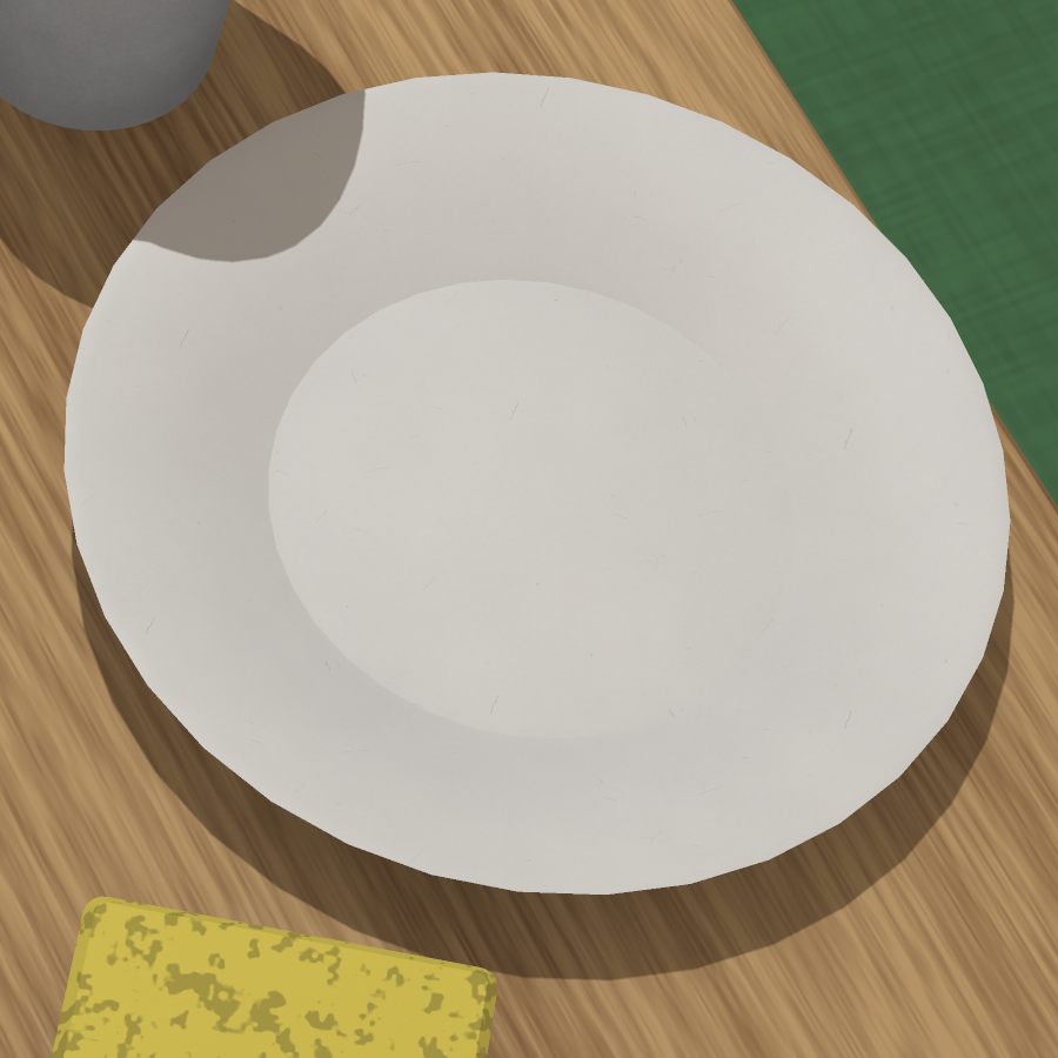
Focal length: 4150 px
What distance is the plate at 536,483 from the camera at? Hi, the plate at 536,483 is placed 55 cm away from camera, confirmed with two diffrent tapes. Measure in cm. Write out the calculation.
Distance from the camera = 55.0 cm (as stated)
No estimate is needed, so the answer is 55.0 cm.
